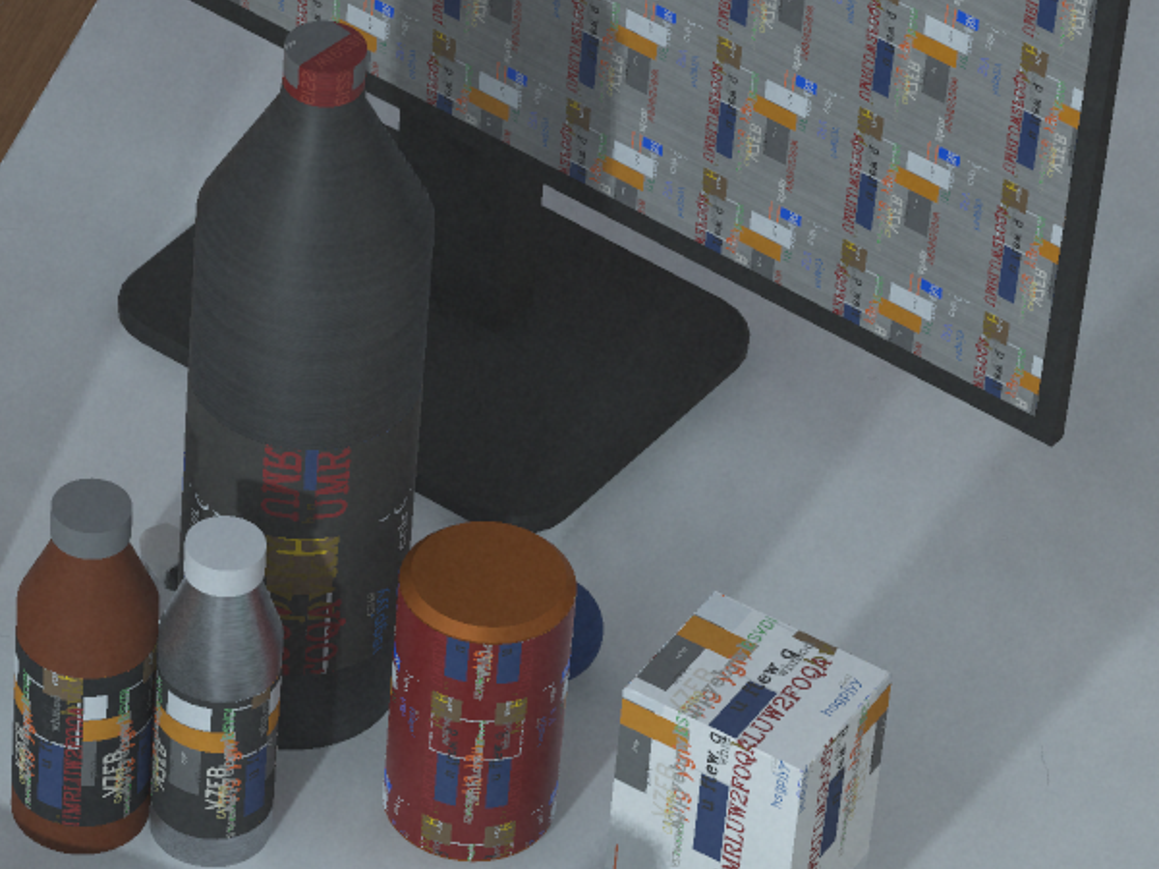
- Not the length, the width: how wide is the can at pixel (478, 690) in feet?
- 0.2 ft.
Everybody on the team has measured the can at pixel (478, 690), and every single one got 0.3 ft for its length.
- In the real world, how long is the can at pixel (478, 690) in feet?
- 0.3 ft.
